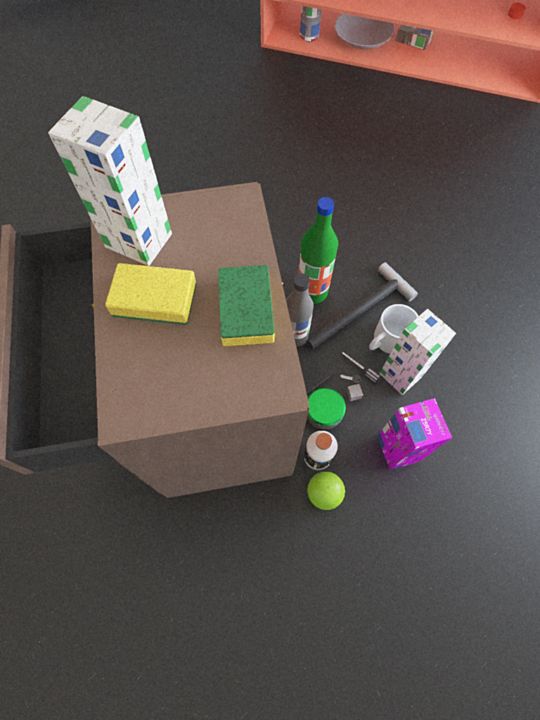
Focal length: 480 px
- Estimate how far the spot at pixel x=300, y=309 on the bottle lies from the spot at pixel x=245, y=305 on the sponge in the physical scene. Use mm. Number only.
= 359
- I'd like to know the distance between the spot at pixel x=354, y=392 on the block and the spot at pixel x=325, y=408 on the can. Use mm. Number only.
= 78
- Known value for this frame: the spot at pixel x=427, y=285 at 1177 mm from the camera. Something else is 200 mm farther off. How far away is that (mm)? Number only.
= 1377
